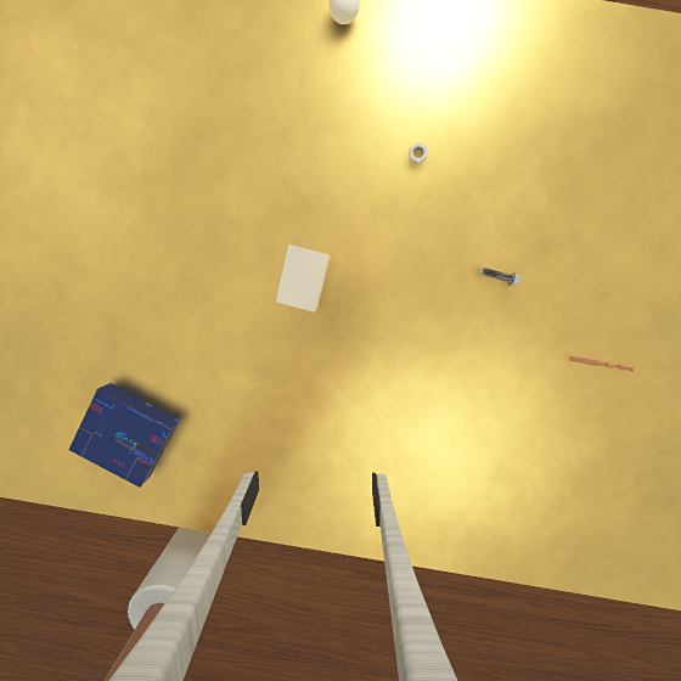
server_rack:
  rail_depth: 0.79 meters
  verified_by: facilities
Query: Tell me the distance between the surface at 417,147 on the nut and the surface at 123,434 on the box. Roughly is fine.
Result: About 0.44 meters.
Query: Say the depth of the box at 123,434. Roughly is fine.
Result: About 0.41 meters.
